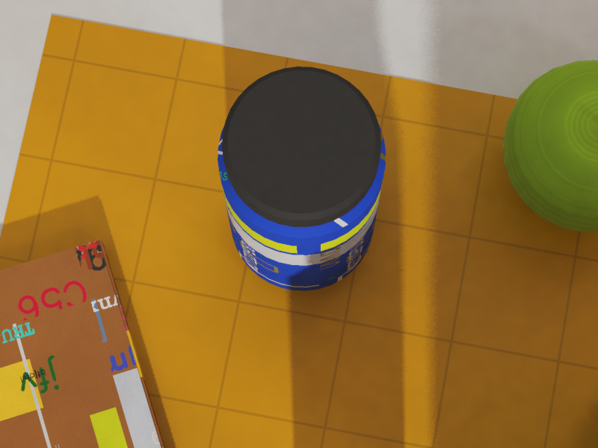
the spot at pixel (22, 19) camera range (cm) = 75.6
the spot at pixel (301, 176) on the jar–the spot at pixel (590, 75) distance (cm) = 15
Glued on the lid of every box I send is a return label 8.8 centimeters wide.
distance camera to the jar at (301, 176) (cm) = 60.1
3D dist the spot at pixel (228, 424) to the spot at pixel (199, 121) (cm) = 13
